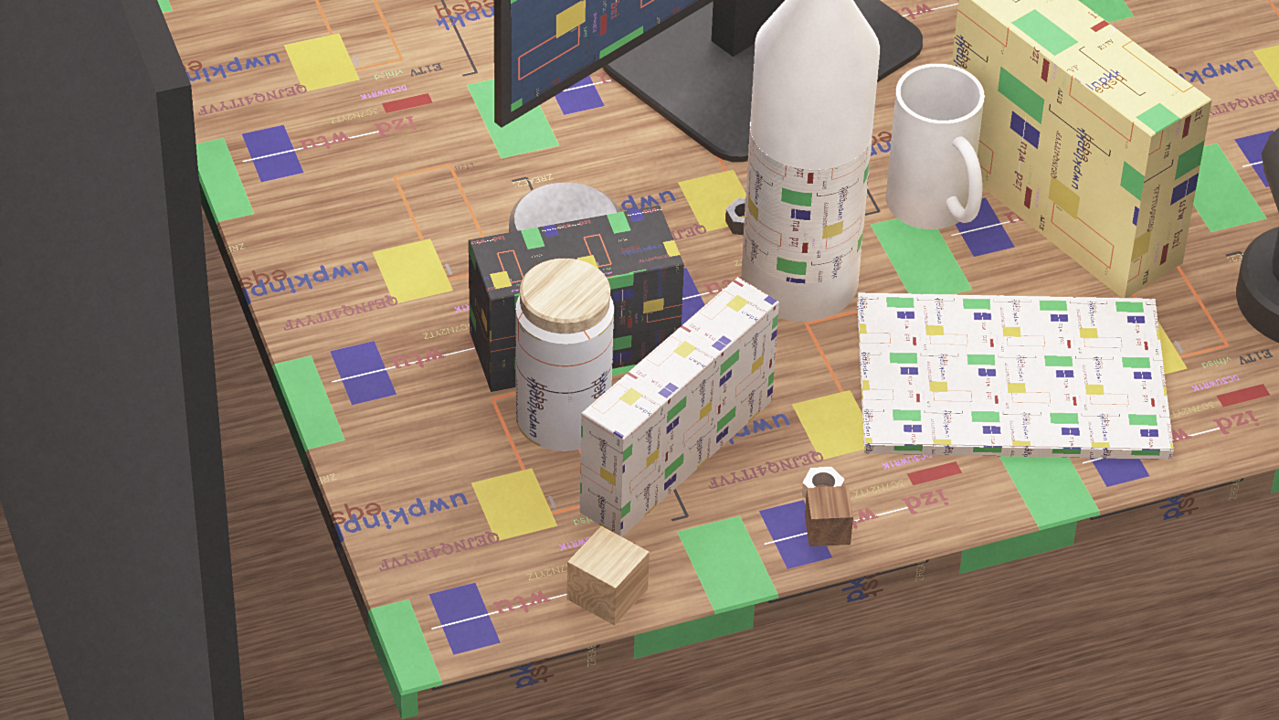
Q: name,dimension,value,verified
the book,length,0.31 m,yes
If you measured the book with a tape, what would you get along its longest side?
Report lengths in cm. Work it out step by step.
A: True span = 31.0 cm (given)
Answer: 31.0 cm
